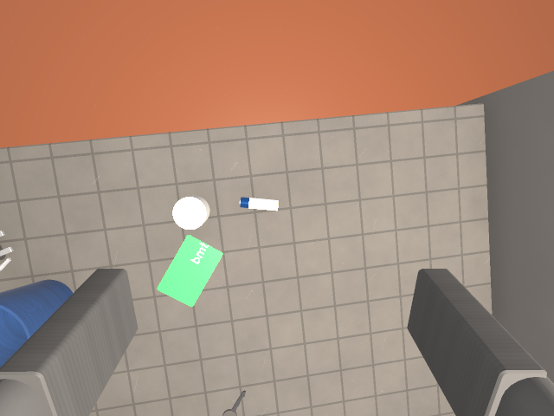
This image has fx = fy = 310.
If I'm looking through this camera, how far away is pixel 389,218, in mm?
440 mm
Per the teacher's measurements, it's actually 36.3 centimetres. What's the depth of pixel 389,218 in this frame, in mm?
363 mm
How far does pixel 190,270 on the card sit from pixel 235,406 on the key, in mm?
170 mm
